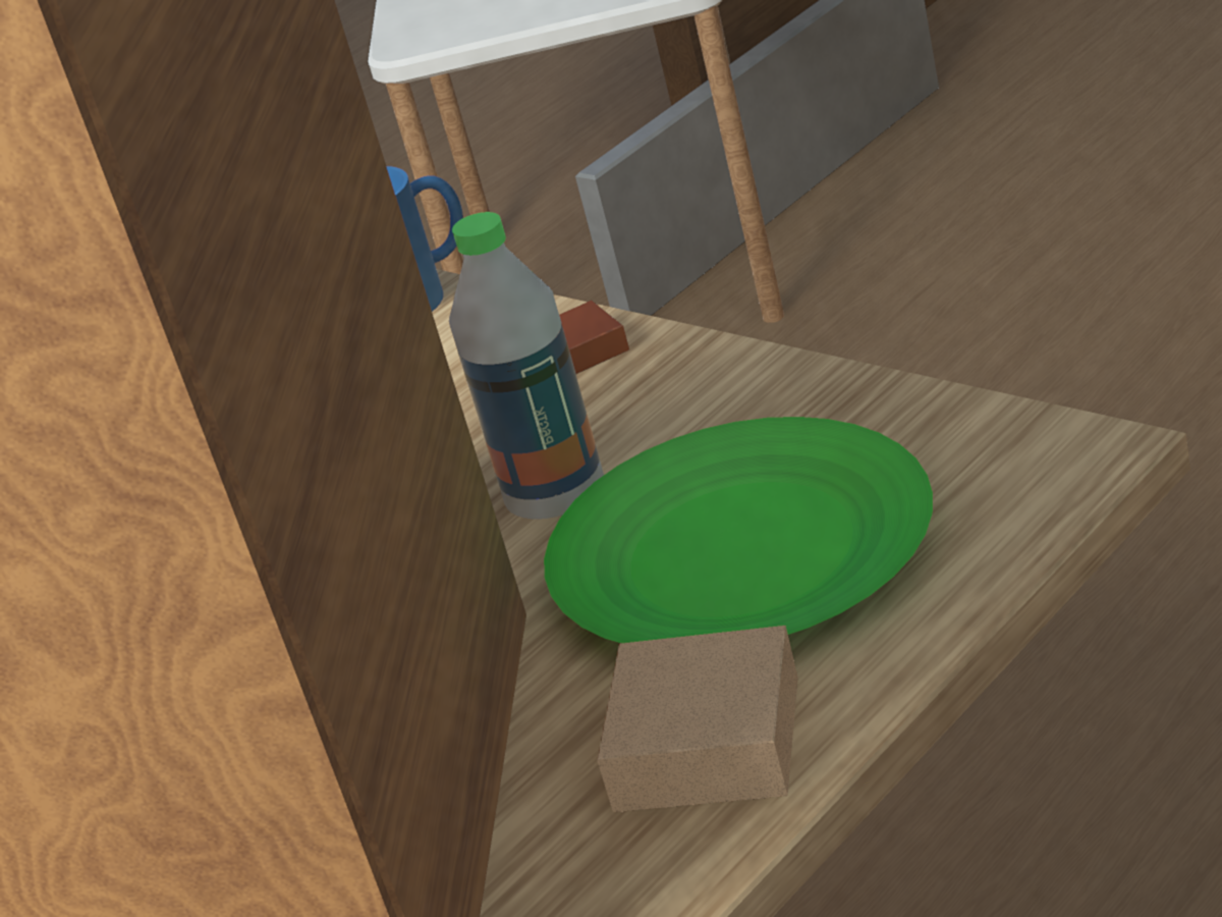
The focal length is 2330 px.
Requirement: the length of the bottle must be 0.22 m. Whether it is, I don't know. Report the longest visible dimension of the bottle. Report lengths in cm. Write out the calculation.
Distance: about 143.9 cm
Edge pixels: (472, 214), (562, 512)
Size in the image = sqrt((562 - 472)^2 + (512 - 214)^2) = 311 px
Actual size = distance * size in the image / focal length = 143.9 * 311 / 2330 = 19.2 cm
